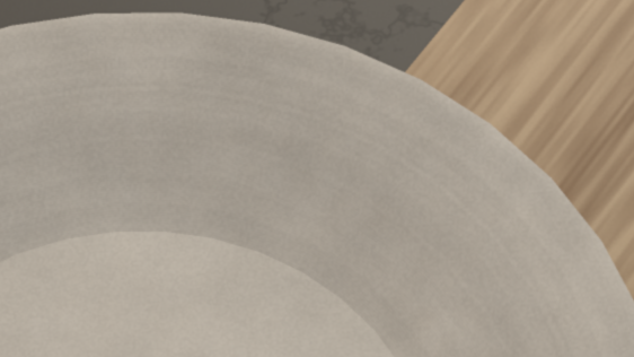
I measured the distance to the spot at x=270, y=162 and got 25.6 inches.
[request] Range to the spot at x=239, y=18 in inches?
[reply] 27.1 inches
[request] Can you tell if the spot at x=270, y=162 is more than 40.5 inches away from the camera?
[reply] no
